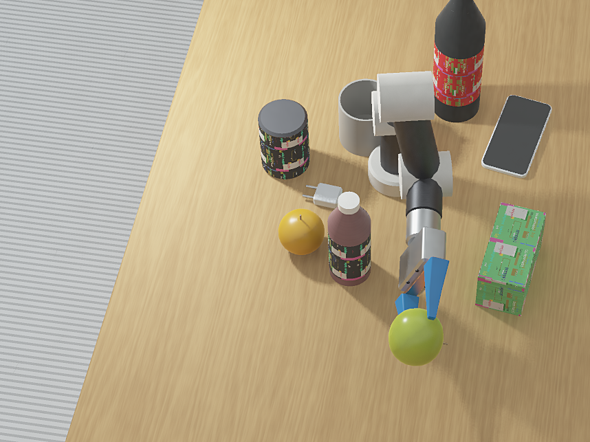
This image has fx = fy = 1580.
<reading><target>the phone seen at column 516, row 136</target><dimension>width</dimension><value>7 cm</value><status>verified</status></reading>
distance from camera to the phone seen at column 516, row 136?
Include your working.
Actual span = 7.0 cm (given)
Opposite edges: (494, 127), (538, 144)
Span in pixels = √((538 - 494)² + (144 - 127)²) = 47 px
Distance = focal length × actual span / span in pixels = 1580 × 7.0 / 47 = 235.3 cm
